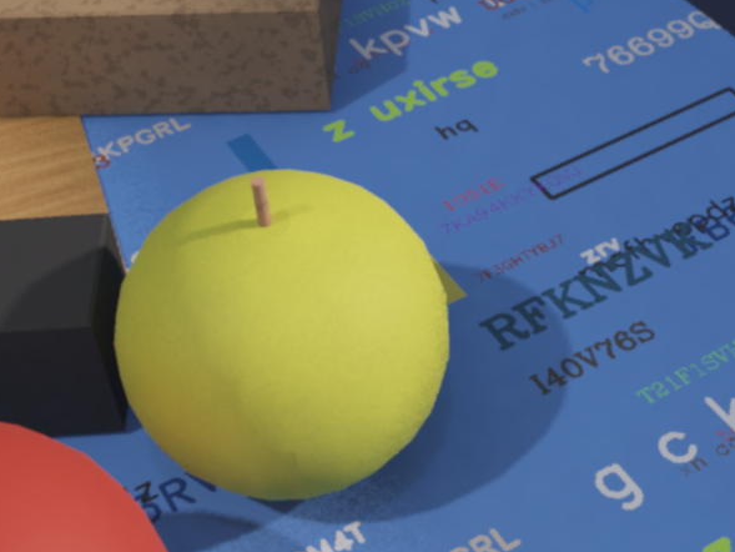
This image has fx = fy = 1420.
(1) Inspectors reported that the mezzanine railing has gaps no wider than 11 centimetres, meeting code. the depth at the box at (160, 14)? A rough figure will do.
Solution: 35 centimetres
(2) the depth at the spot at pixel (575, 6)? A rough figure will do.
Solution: 40 centimetres
